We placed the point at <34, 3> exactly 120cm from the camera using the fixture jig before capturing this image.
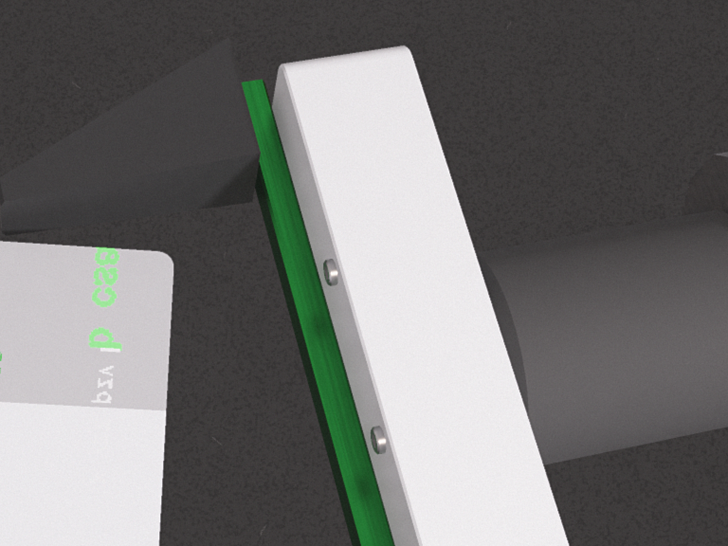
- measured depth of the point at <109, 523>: 27cm
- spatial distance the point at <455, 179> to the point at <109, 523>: 88cm
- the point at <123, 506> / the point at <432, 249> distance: 5cm
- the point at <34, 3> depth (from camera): 120cm
